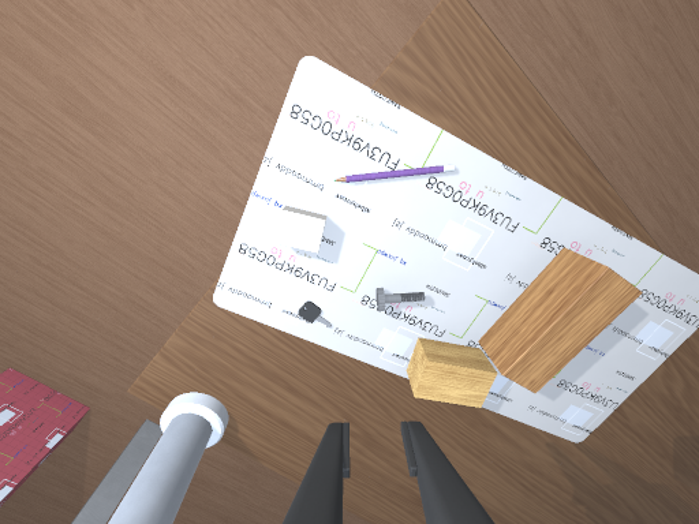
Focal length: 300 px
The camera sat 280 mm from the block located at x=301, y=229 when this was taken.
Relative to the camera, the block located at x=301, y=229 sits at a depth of 280 mm.
